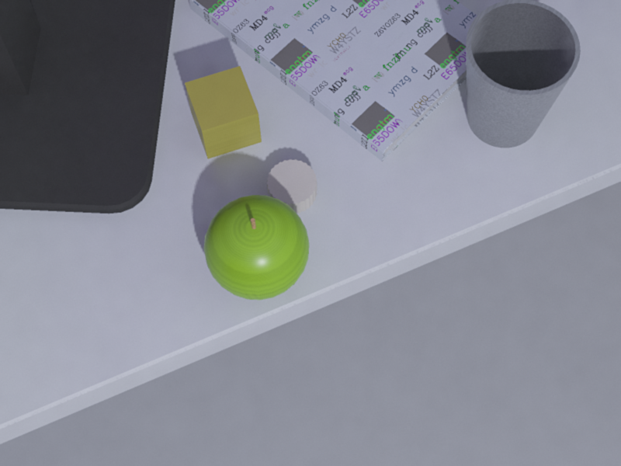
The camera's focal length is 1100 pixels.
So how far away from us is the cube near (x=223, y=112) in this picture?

About 71.1 centimetres

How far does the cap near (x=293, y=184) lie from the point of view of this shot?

About 71.5 centimetres

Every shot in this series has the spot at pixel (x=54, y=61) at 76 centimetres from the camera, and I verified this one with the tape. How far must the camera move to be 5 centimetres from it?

71 centimetres

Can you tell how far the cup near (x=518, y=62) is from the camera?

About 73.1 centimetres

